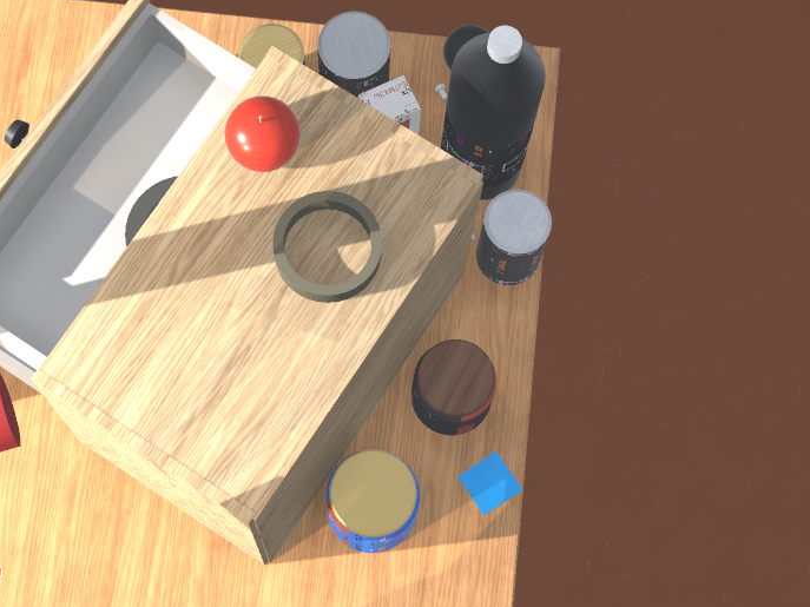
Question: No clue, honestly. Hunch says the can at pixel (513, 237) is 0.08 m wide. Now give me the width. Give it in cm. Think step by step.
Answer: Depth: about 171.4 cm
Endpoints: (482, 227), (544, 247)
Size in the image = sqrt((544 - 482)^2 + (247 - 227)^2) = 65 px
Focal length: about 1760 px
Actual size = depth * size in the image / focal length = 171.4 * 65 / 1760 = 6.3 cm
